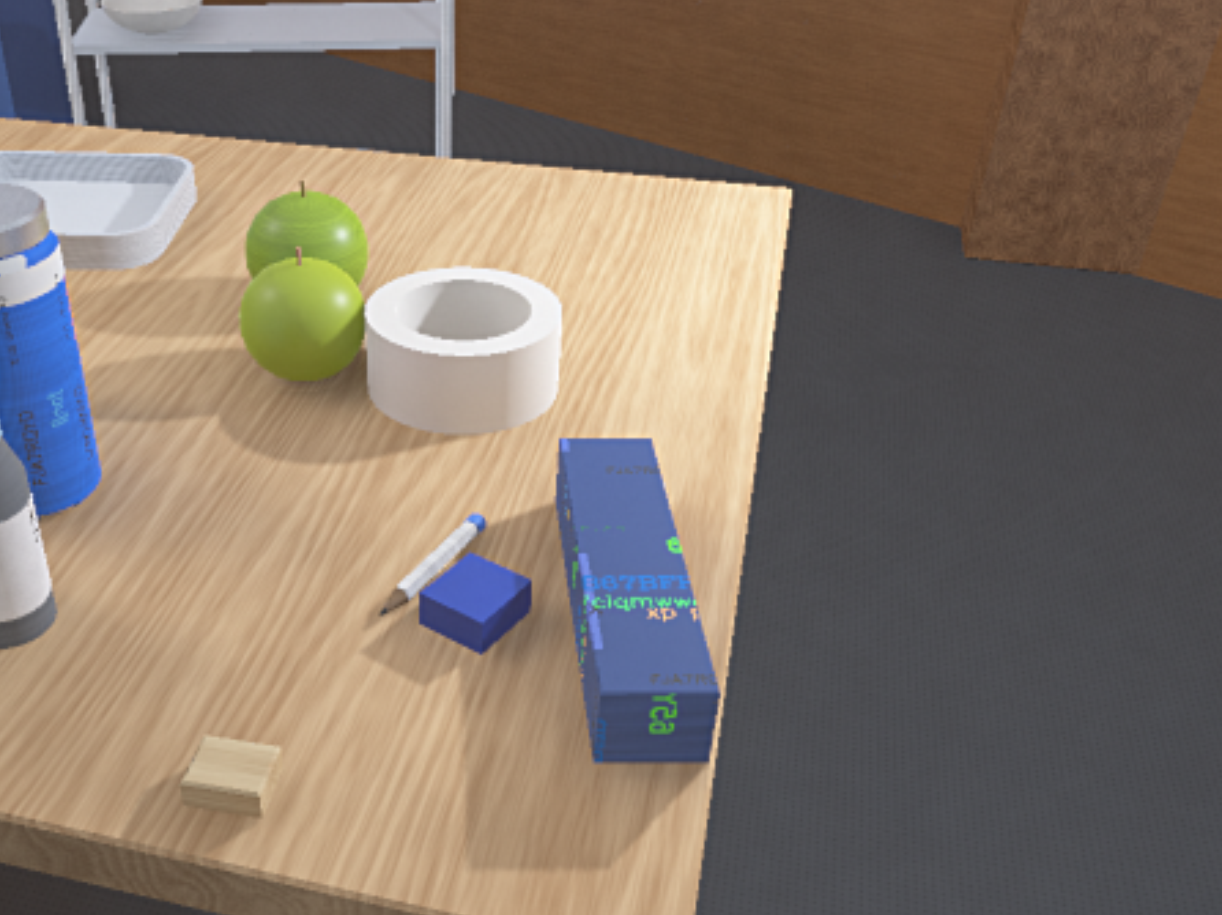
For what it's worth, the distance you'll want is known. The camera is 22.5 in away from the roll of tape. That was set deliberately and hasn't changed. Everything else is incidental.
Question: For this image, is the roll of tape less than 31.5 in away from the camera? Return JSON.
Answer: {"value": true}

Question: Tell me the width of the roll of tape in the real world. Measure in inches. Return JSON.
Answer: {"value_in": 3.4}

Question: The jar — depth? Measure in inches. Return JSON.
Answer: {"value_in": 19.1}

